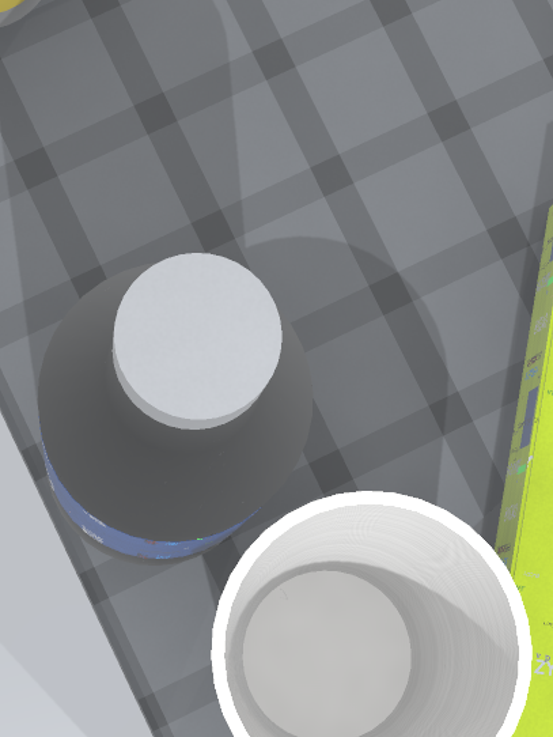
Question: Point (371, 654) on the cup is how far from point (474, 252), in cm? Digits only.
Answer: 11.6

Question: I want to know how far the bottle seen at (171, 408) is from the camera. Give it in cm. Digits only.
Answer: 41.2

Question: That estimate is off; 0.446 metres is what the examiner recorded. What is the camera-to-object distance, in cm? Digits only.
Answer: 44.6

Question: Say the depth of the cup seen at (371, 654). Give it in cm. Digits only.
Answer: 68.8

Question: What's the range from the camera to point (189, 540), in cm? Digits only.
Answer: 56.8

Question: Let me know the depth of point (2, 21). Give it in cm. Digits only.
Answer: 70.2

